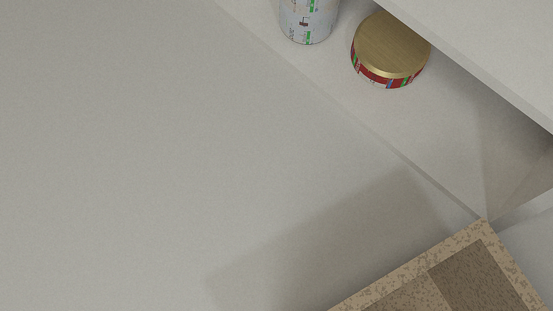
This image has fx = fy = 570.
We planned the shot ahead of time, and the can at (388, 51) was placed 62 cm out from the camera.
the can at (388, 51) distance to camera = 62 cm
